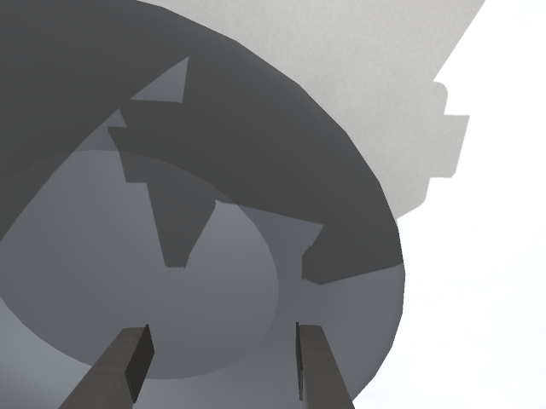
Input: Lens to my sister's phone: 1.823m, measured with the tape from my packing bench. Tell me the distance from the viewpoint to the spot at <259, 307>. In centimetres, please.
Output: about 13.5 centimeters
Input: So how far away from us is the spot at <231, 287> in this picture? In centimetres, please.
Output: about 13.1 centimeters
